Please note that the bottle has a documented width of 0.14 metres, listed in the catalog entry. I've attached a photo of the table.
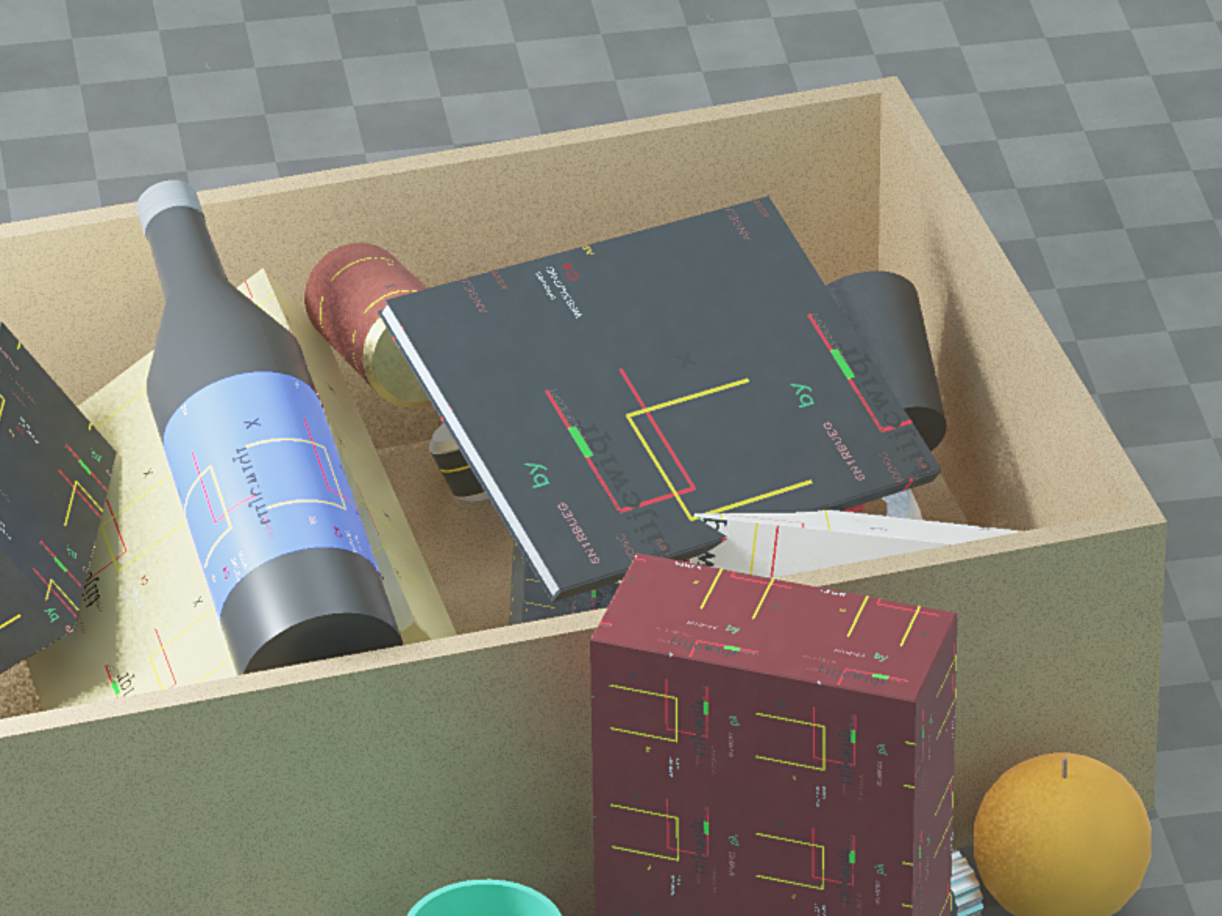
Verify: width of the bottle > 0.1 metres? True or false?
true

